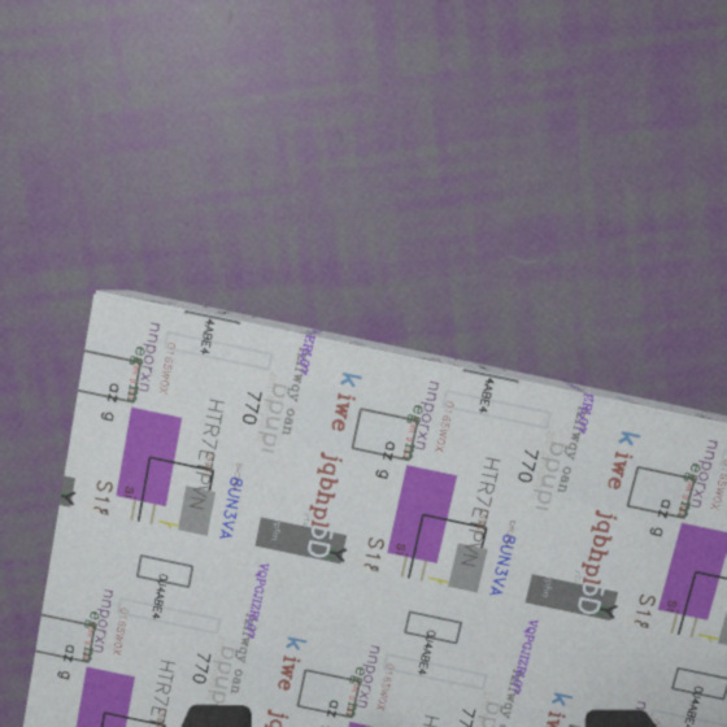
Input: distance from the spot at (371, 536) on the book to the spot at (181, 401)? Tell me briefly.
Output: Estimated: 6.2 centimetres.
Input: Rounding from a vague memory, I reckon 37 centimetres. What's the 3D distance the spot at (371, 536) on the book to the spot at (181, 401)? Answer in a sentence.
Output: That's roughly 6.2 centimetres.
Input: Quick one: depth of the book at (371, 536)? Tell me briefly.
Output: Roughly 18.3 centimetres from the viewpoint.
